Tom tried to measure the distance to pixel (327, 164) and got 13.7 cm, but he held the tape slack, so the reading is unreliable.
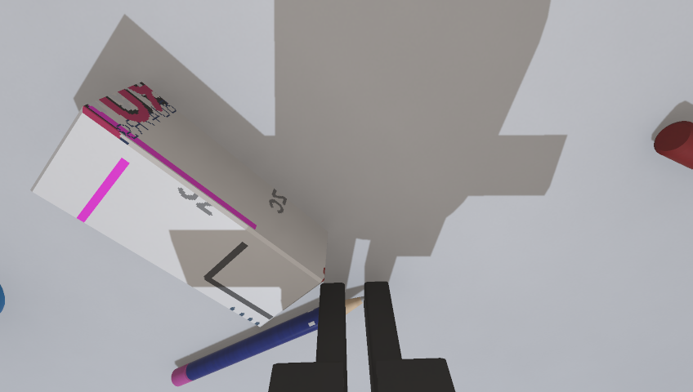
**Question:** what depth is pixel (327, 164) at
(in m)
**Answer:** 0.1

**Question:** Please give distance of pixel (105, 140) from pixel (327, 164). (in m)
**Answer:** 0.054

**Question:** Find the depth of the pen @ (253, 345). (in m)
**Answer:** 0.135

